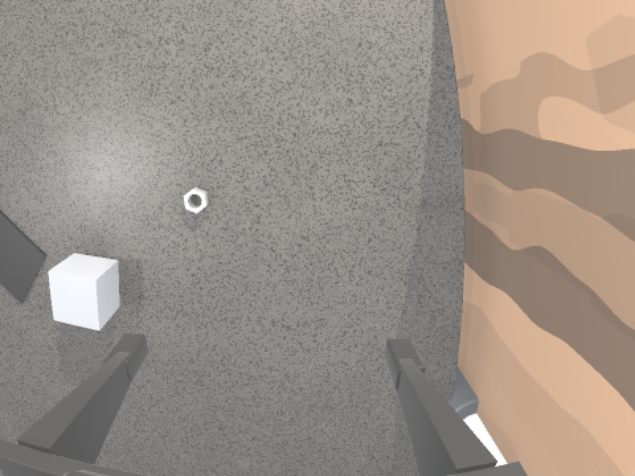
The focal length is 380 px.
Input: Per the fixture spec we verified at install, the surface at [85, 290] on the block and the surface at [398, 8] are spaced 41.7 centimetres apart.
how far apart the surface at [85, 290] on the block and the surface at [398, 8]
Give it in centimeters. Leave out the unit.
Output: 41.7
